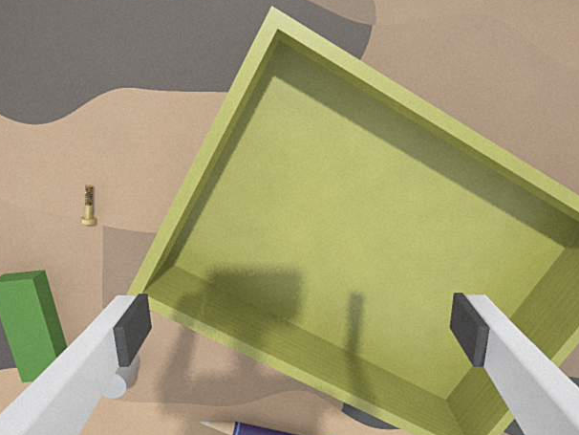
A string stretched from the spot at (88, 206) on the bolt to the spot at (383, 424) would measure 23cm.
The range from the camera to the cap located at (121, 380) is 24.2cm.
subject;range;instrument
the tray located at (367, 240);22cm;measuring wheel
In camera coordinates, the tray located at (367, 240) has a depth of 22cm.
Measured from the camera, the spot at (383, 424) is 25.7cm away.
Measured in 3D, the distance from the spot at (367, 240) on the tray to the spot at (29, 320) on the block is 18.2cm.
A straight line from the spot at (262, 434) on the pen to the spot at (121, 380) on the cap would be 8.8cm long.
